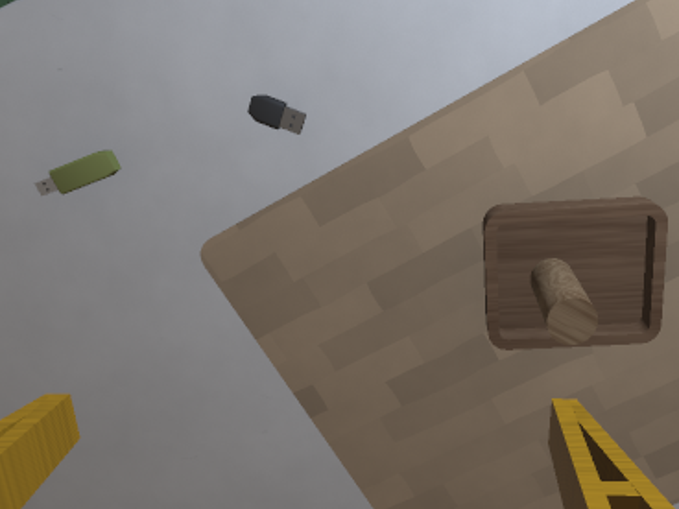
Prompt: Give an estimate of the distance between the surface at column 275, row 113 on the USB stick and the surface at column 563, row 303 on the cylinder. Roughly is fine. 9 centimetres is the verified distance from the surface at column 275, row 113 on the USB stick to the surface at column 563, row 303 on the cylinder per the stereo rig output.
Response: I get 9 centimetres.

